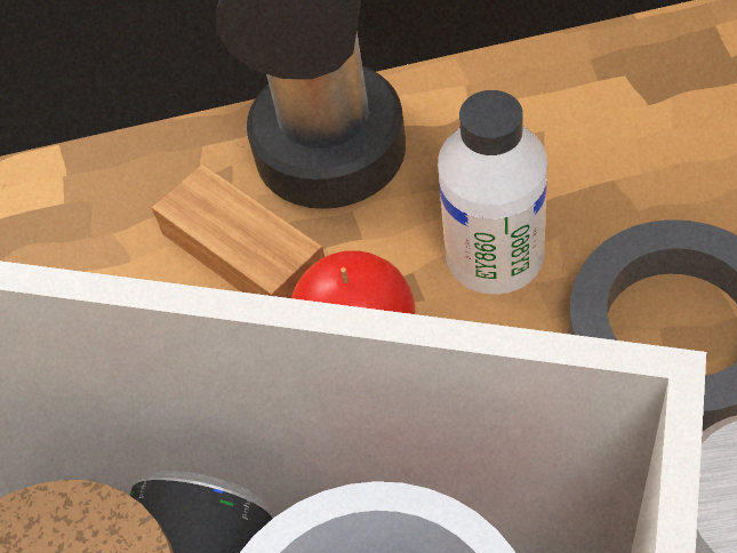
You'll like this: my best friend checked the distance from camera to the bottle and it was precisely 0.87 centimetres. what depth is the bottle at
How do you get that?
0.87 centimetres can't be right, so I'll go by the picture.
Real size ≈ 5.2 cm
Opposite edges: (440, 192), (545, 192)
Apparent size = 545 - 440 = 105 px
Focal length ≈ 1170 px
Distance = focal length × real size / apparent size = 1170 × 5.2 / 105 = 57.9 cm
